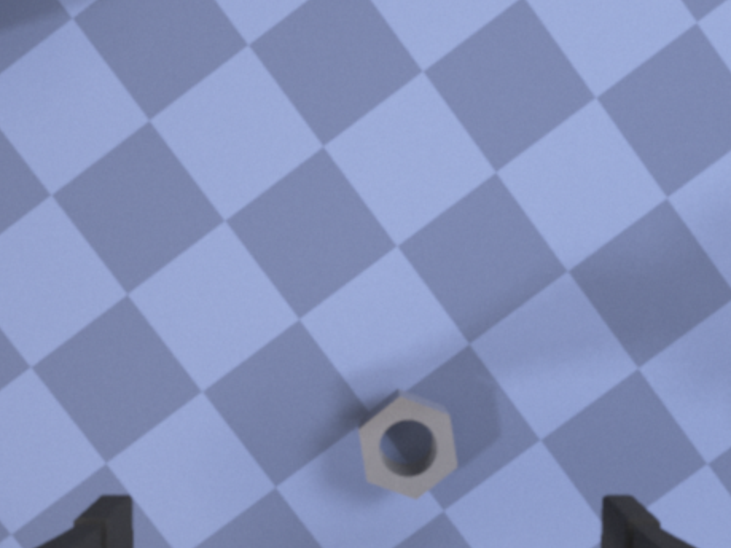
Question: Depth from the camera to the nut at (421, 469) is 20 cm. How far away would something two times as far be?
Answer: 40 cm

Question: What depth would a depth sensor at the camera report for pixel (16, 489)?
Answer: around 21 cm

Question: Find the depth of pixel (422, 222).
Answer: around 20.9 cm

